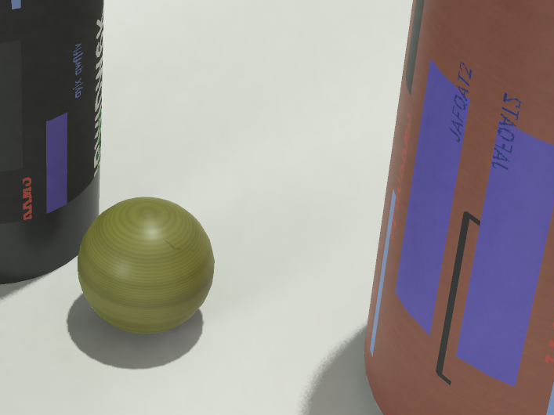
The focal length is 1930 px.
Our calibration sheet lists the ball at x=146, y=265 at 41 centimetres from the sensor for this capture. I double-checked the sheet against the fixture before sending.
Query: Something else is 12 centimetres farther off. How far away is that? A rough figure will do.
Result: 53 centimetres.
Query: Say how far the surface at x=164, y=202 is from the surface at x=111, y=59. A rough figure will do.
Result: Approx. 10 centimetres.
